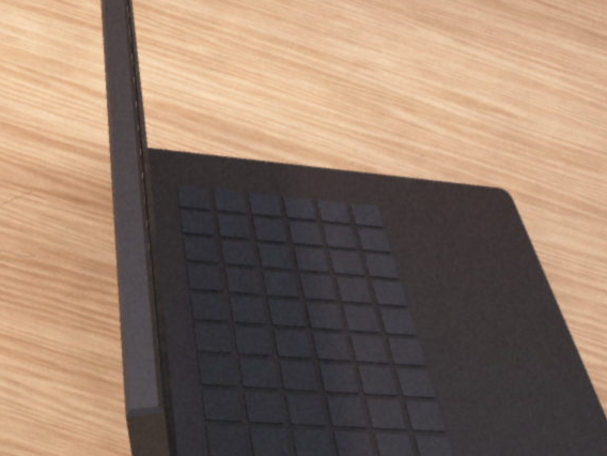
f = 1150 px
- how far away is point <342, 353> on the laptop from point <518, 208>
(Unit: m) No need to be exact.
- 0.19 metres.
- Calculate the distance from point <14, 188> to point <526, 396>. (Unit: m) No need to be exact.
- 0.27 metres.
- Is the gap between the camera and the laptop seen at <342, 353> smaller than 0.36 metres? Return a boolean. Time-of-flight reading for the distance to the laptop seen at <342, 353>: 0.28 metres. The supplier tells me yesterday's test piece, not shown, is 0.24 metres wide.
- True.
